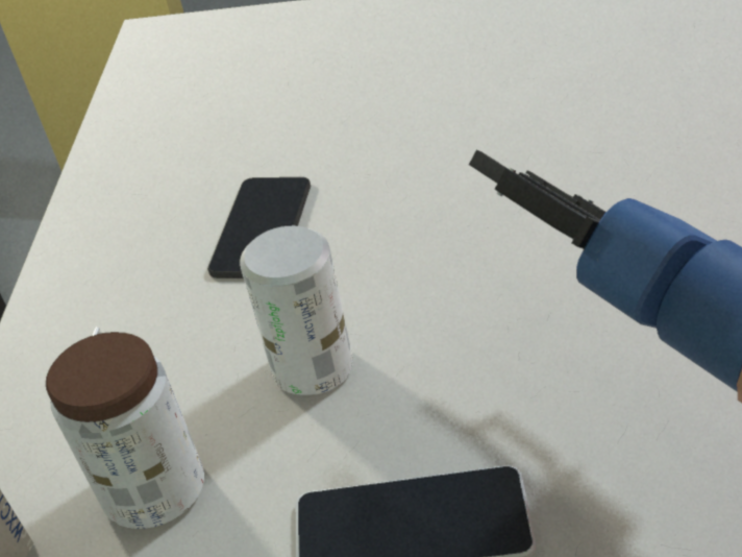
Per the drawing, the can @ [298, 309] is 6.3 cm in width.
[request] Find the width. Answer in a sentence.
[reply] The width across the can @ [298, 309] works out to 6.3 cm.
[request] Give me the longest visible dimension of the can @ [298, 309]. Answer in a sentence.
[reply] The true length of the can @ [298, 309], not its pixel size, is 13.3 cm.
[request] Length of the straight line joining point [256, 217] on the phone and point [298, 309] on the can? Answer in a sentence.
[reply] A straight line from point [256, 217] on the phone to point [298, 309] on the can would be 25.7 cm long.
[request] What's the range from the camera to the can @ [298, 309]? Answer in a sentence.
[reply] The camera is separated from the can @ [298, 309] by 75.9 cm.
